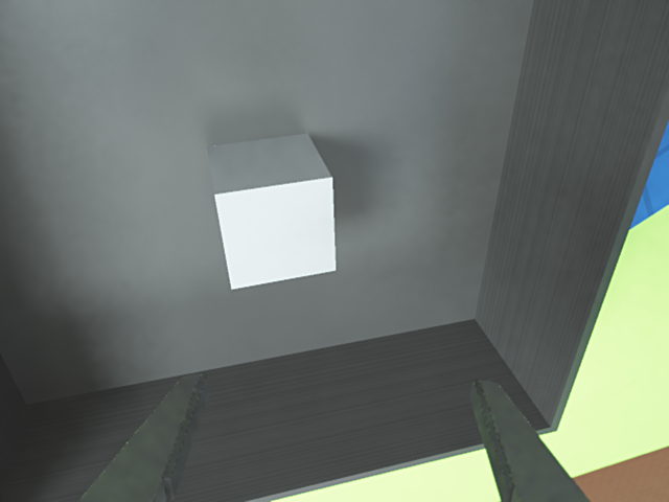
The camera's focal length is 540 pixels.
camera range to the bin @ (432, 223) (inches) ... 10
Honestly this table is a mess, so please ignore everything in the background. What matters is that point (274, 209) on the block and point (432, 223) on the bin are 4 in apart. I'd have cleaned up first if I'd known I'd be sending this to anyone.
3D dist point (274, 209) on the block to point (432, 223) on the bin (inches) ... 4
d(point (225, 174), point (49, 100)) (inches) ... 3
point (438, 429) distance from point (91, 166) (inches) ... 7
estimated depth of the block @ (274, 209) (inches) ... 8
